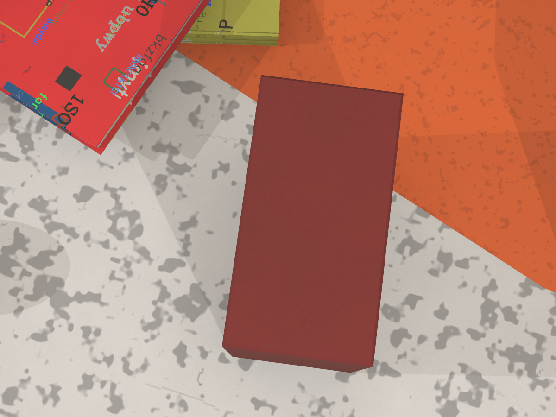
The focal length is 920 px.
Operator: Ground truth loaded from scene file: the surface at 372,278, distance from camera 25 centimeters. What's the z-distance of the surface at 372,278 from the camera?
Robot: 25 centimeters
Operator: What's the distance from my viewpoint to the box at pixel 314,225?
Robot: 25.3 centimeters
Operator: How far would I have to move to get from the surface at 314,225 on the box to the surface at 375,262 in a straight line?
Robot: 1.9 centimeters
